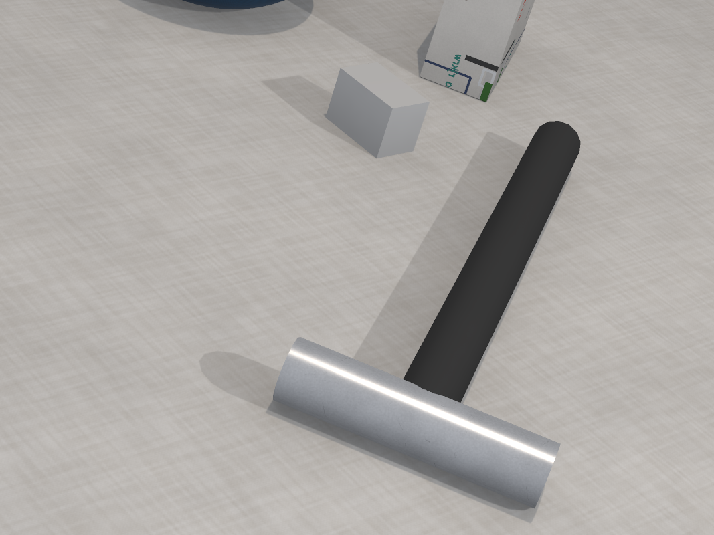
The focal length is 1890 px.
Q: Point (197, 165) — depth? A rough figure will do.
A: Depth: 88 centimetres.
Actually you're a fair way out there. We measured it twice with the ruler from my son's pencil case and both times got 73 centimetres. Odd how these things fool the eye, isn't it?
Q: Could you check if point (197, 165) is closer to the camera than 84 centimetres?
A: Yes.
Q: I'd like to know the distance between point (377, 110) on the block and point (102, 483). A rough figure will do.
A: 26 centimetres
